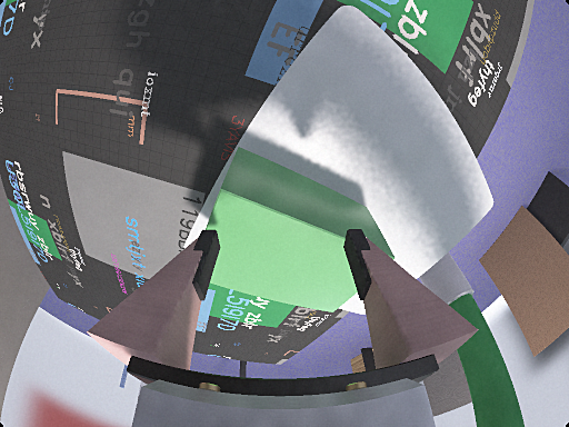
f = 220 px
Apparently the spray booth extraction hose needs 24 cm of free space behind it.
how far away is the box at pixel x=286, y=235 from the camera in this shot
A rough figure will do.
That's 12 cm.

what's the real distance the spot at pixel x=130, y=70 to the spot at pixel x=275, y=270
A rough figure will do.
About 18 cm, straight-line.

